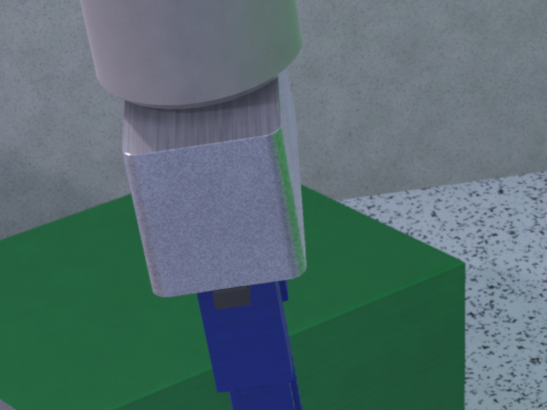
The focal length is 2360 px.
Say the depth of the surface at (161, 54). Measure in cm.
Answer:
approx. 62.2 cm
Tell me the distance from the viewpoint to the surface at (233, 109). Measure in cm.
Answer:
approx. 62.9 cm
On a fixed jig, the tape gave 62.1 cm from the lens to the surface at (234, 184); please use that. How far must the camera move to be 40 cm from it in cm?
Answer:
22.1 cm
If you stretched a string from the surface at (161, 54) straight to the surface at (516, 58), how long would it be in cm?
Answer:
approx. 331.7 cm
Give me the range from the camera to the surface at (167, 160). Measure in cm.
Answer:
approx. 61.7 cm
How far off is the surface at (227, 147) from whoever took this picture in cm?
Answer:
approx. 61.5 cm
